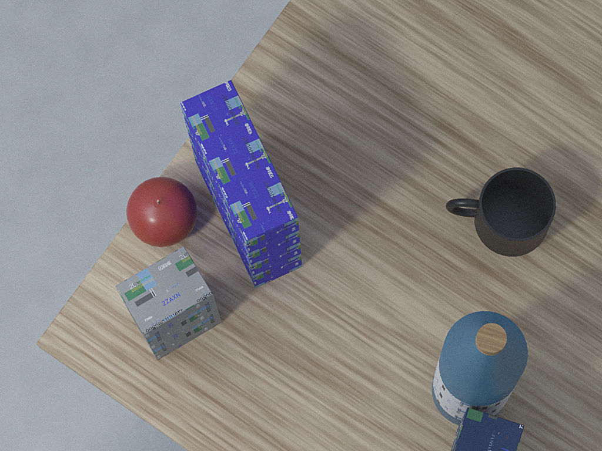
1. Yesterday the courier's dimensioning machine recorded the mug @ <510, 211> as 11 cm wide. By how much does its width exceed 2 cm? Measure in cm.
9 cm.
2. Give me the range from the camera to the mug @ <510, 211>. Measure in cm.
255 cm.
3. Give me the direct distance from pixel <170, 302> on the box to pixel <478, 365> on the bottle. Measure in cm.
42 cm.
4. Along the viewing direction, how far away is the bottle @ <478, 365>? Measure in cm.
217 cm.
